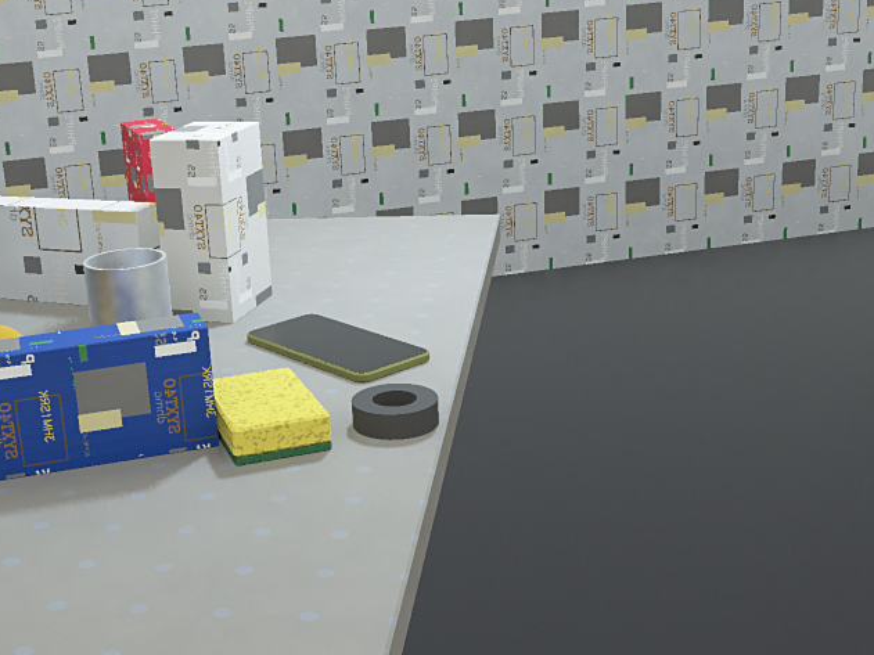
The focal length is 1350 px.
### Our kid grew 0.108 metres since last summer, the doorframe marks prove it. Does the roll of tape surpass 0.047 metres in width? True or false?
True.

